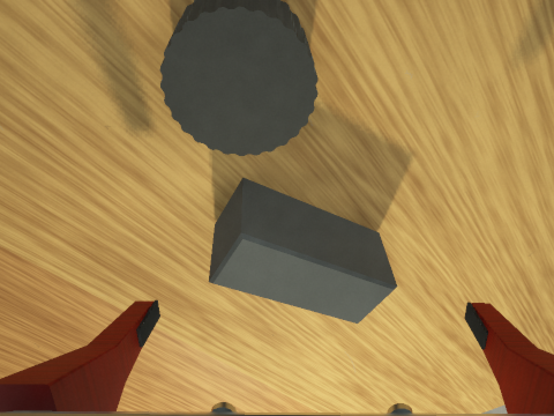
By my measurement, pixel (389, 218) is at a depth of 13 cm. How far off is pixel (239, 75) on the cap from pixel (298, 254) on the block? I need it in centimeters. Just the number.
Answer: 5
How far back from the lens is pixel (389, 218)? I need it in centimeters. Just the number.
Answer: 13
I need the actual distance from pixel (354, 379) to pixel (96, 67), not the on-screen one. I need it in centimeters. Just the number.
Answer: 18
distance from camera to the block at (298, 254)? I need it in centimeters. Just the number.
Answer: 10
